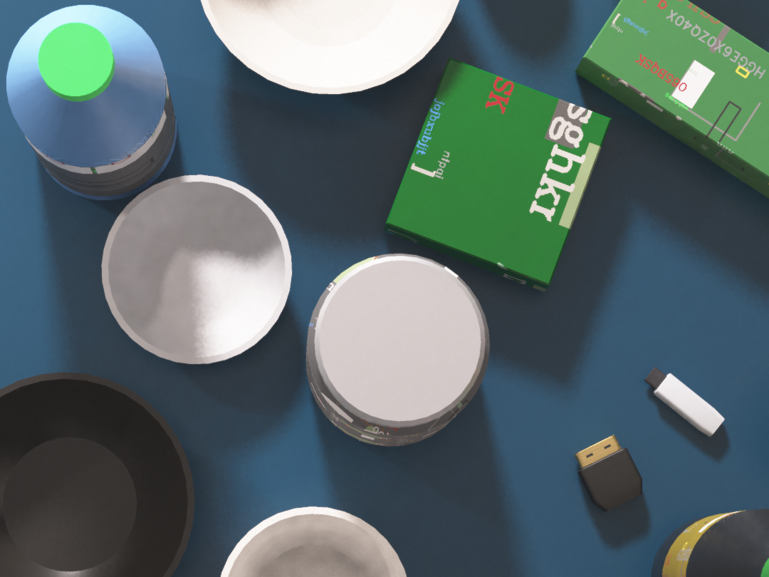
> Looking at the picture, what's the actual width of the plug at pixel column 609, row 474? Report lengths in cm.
roughly 2.5 cm
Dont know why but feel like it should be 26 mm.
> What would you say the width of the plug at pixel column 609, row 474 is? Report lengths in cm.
I'd say 2.5 cm.
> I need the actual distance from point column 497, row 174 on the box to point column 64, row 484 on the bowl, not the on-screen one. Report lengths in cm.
Estimated: 24.2 cm.
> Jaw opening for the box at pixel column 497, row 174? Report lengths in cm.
Looks like 7.9 cm.
